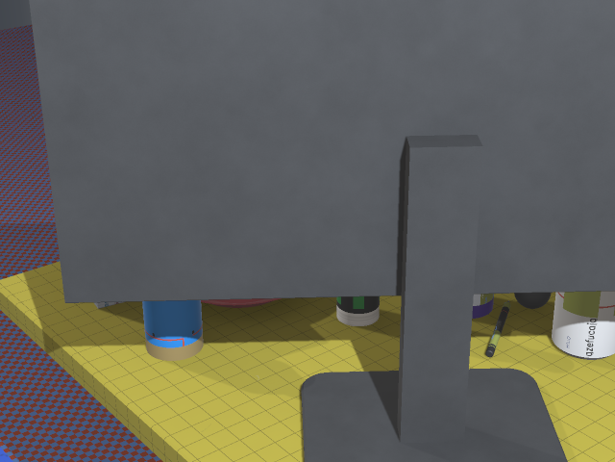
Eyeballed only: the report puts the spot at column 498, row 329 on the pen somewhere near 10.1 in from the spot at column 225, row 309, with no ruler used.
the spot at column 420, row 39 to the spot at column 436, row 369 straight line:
10.8 in
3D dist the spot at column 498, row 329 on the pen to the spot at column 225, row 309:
11.3 in
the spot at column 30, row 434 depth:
96.9 in
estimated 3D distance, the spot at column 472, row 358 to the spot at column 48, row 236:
98.4 in
